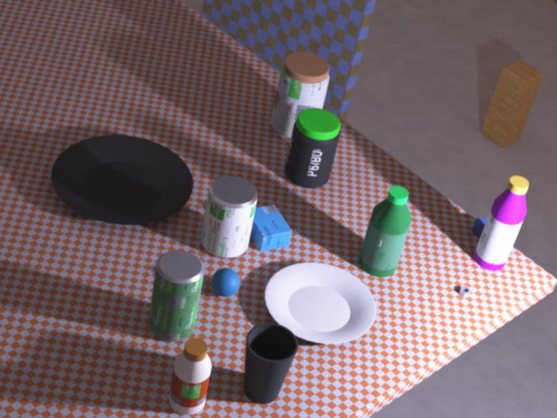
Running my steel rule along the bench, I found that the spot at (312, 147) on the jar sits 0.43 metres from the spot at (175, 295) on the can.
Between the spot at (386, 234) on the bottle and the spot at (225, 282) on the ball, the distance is 0.26 metres.
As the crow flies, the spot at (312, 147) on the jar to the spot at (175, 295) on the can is 0.43 metres.
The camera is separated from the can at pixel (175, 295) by 1.54 metres.
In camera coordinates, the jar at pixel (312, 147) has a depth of 1.85 metres.
